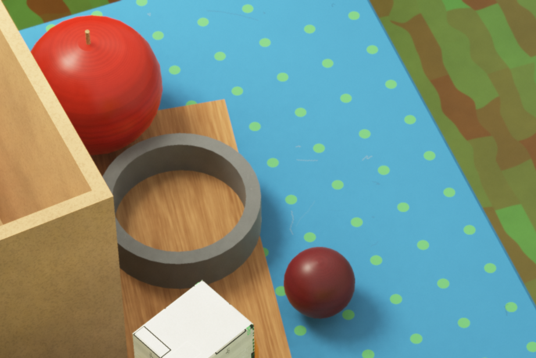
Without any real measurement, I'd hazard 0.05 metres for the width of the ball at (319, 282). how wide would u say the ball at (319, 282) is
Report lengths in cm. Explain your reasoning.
Depth ≈ 153.1 cm
Edge pixels: (283, 282), (354, 282)
Span in pixels = 354 - 283 = 71 px
Focal length ≈ 2770 px
Actual span = depth * span in pixels / focal length = 153.1 * 71 / 2770 = 3.9 cm
